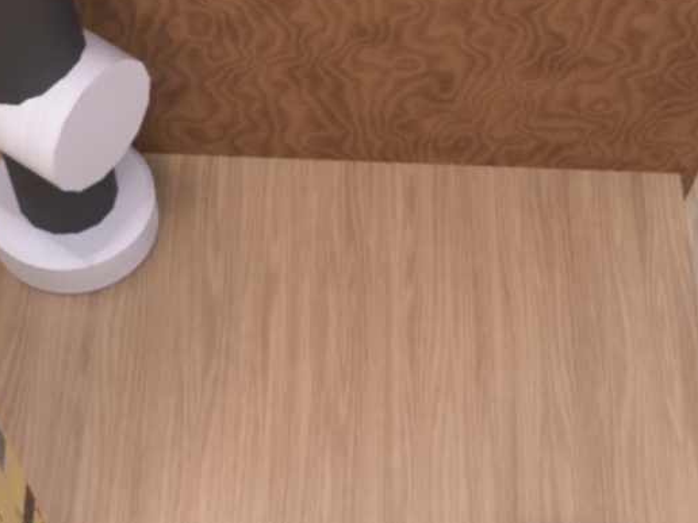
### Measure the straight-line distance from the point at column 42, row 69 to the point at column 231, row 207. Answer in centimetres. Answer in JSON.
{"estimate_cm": 20.3}

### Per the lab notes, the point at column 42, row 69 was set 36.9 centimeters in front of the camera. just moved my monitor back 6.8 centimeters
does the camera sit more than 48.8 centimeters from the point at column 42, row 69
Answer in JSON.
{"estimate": false}

